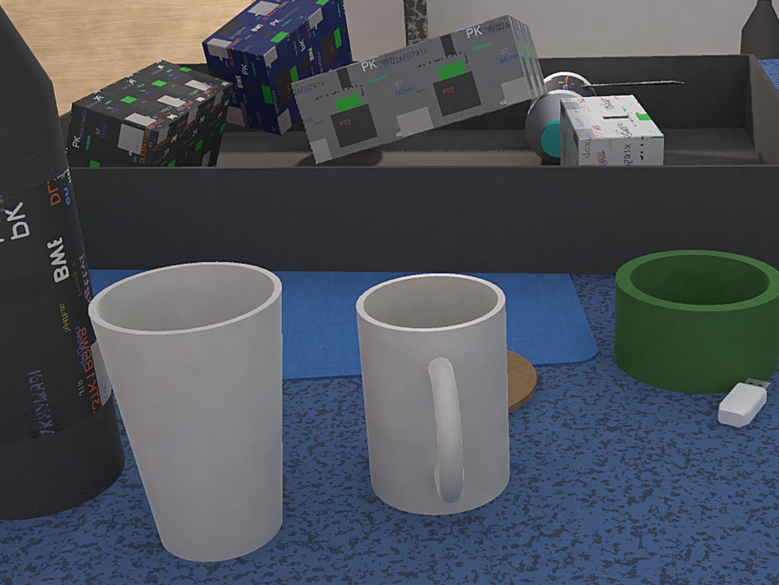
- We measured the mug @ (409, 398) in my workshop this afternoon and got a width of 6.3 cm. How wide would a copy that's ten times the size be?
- 63 cm.
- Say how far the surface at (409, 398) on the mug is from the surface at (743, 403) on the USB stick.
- 18.5 cm.
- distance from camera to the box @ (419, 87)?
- 76.3 cm.
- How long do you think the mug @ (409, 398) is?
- 11 cm.
